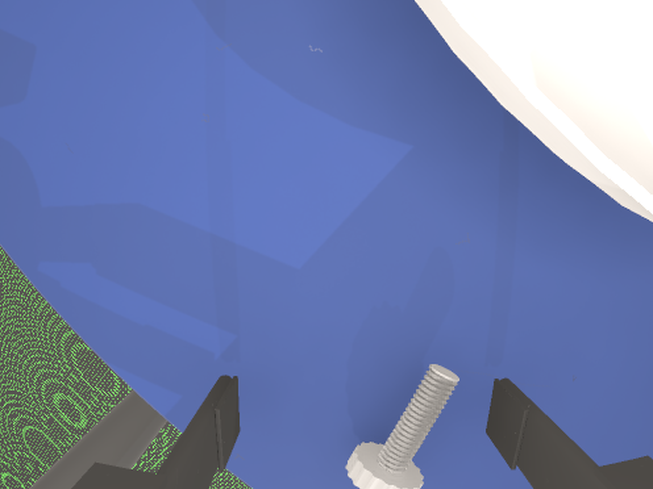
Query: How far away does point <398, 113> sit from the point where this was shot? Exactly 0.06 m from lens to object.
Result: 0.06 m
